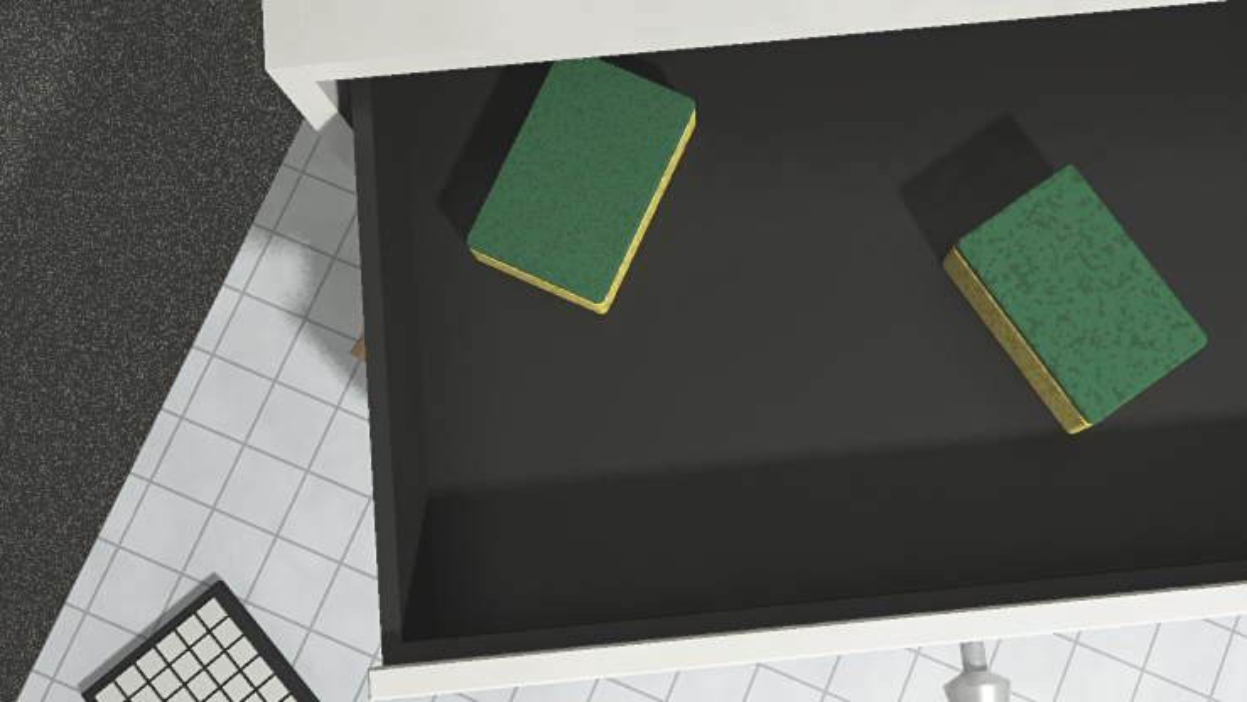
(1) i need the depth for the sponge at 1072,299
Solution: Approx. 52.8 cm
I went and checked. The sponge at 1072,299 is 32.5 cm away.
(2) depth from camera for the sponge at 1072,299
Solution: 32.5 cm
